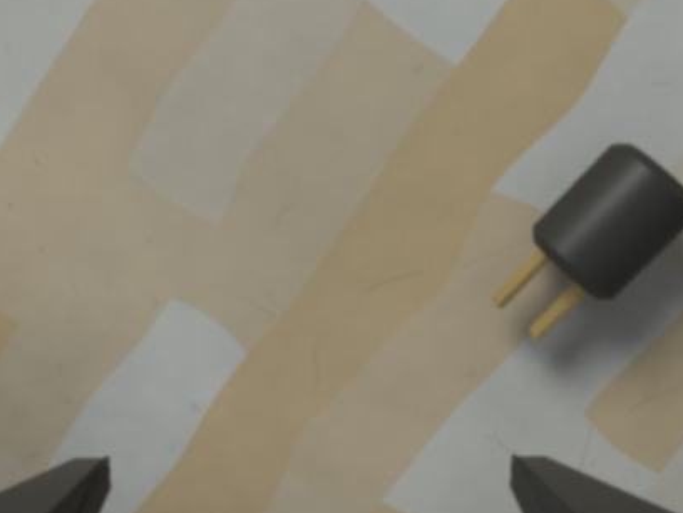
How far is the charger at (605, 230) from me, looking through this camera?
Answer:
Approximately 192 mm.
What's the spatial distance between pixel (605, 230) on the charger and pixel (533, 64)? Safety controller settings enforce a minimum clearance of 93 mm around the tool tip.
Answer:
Approximately 44 mm.
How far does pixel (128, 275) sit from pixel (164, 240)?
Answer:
Approximately 14 mm.
